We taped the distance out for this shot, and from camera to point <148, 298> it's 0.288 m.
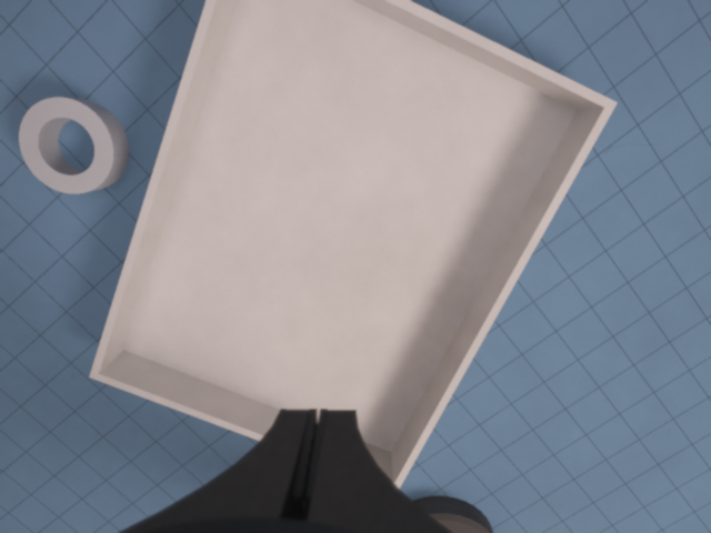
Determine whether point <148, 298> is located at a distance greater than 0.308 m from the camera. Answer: No.
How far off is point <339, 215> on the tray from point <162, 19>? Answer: About 0.136 m.
